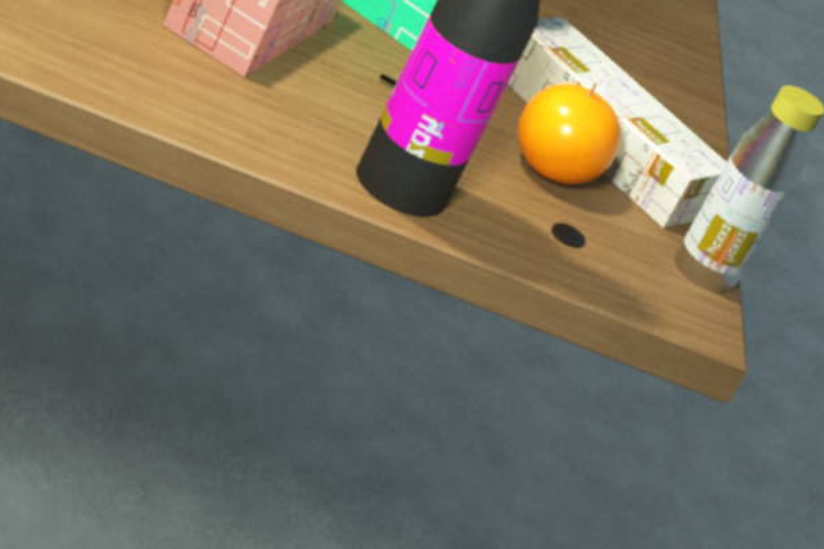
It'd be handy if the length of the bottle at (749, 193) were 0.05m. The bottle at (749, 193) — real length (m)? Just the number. 0.14
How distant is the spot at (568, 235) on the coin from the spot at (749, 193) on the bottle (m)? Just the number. 0.12
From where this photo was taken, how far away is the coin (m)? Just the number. 1.65
